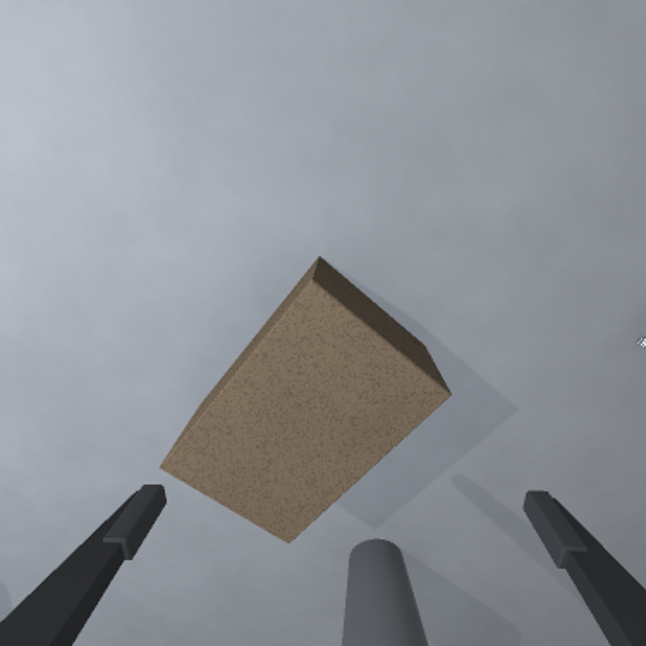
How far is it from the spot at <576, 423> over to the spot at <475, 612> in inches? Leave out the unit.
8.3

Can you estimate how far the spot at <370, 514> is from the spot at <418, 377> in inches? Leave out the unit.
6.8

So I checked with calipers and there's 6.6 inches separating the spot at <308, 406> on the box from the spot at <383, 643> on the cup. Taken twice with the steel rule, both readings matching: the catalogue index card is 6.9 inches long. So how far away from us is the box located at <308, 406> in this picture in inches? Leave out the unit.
7.6

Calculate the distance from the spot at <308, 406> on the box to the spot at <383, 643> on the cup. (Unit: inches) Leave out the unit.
6.6

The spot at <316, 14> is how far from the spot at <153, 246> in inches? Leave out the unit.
5.8

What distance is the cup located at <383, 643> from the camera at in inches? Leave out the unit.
8.7

